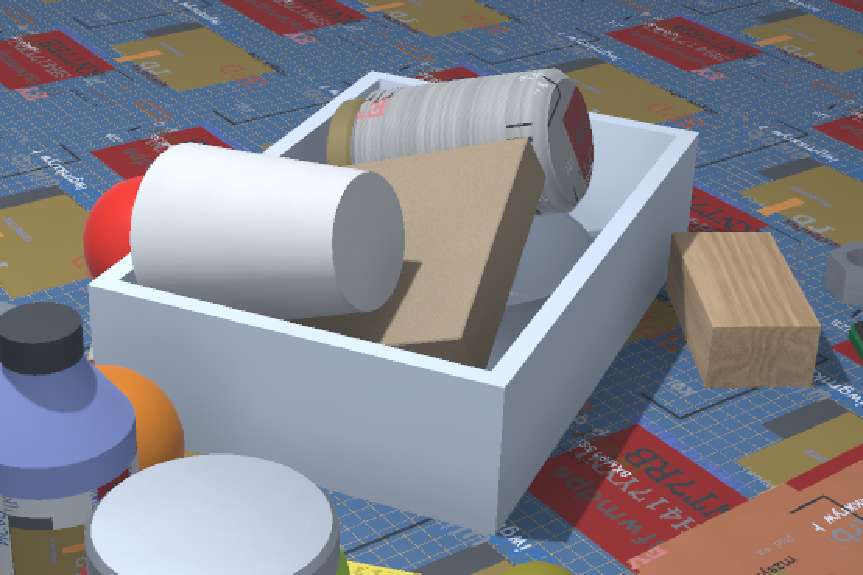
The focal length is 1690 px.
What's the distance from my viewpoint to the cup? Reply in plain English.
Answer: It's roughly 72.7 cm from the lens.
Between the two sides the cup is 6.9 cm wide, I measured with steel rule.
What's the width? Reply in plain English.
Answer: You said it's 6.9 cm.
